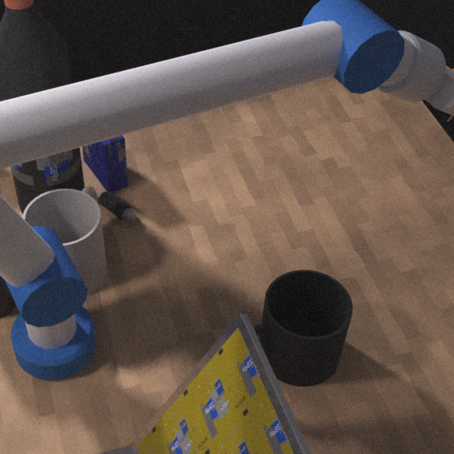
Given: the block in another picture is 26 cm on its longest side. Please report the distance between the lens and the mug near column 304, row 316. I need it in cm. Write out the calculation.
Real size ~ 12.3 cm
Opposite edges: (285, 383), (316, 271)
Size in the image = sqrt((316 - 285)**2 + (383 - 271)**2) = 116 px
Focal length ~ 800 px
Depth = focal length * real size / size in the image = 800 * 12.3 / 116 = 84.8 cm
